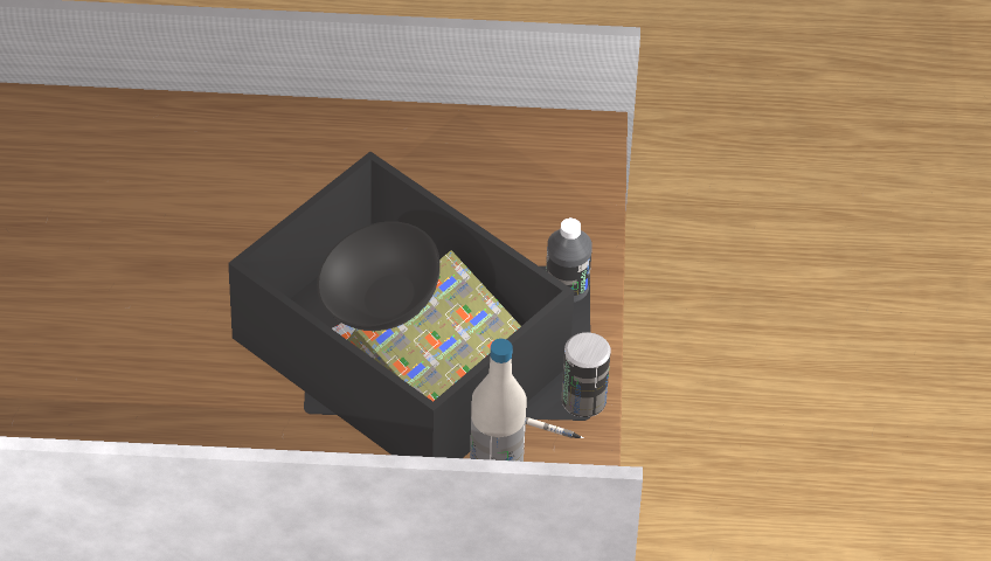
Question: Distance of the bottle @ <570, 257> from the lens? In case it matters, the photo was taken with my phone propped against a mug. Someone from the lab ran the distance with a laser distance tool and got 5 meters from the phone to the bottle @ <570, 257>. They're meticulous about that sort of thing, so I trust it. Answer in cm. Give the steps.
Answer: Depth ≈ 500.0 cm, as given
There's nothing to calculate: the depth is 500.0 cm.
